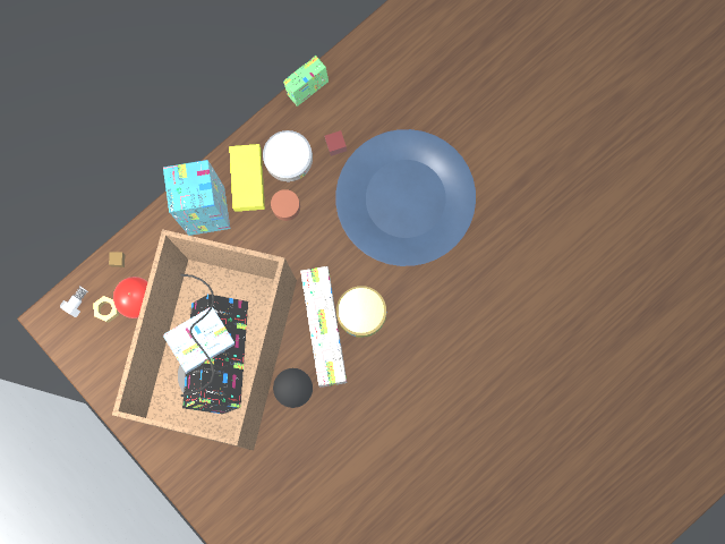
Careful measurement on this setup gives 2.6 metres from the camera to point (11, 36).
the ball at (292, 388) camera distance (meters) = 1.7
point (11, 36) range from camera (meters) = 2.6
